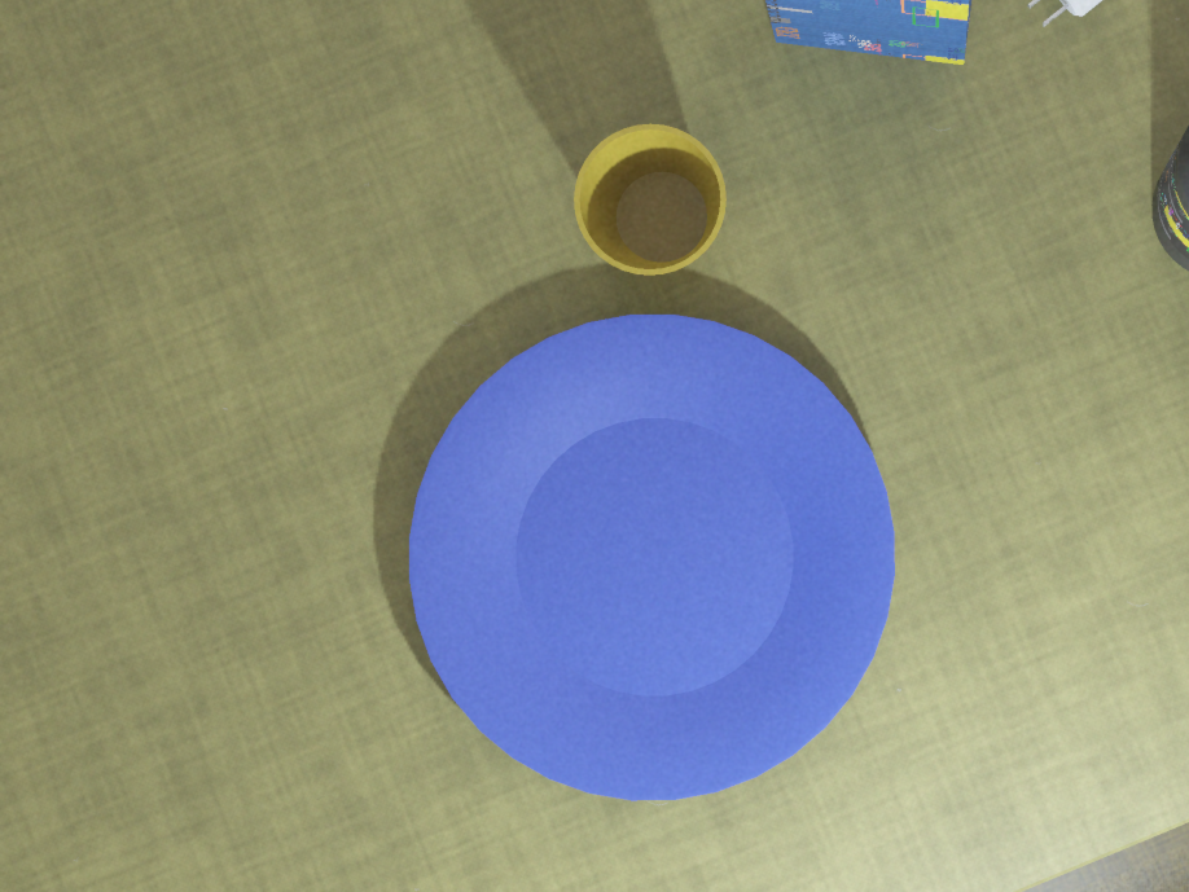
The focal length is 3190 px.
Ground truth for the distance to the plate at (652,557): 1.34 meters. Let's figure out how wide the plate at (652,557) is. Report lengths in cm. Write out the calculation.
Depth ≈ 134.0 cm (your figure)
Opposite edges: (409, 557), (894, 557)
Size in the image = 894 - 409 = 485 px
Actual size = depth * size in the image / focal length = 134.0 * 485 / 3190 = 20.4 cm
